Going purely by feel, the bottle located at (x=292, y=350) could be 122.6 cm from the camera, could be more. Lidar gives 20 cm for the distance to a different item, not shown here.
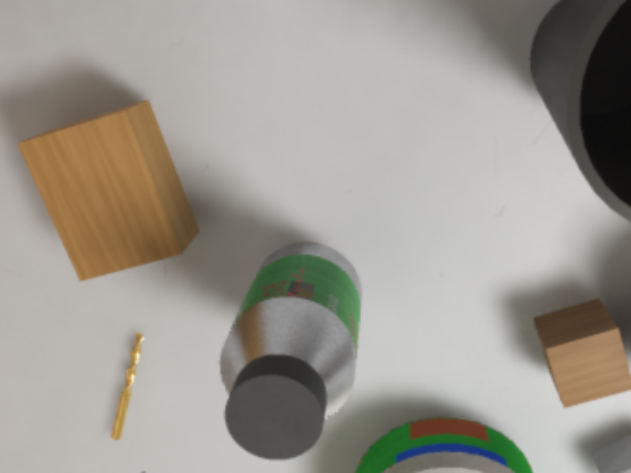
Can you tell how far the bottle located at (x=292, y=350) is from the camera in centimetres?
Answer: Depth: 22.5 cm.
